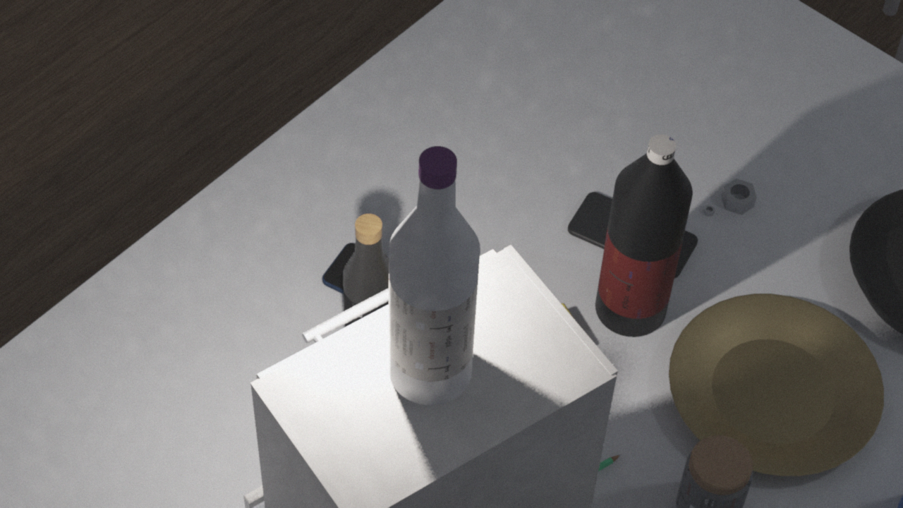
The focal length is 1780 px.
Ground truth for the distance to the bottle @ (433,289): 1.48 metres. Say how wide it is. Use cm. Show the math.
Distance = 148.0 cm, as given
Edges: (389, 275), (478, 275)
Size in pixels = 478 - 389 = 89 px
Actual size = distance * size in pixels / focal length = 148.0 * 89 / 1780 = 7.4 cm
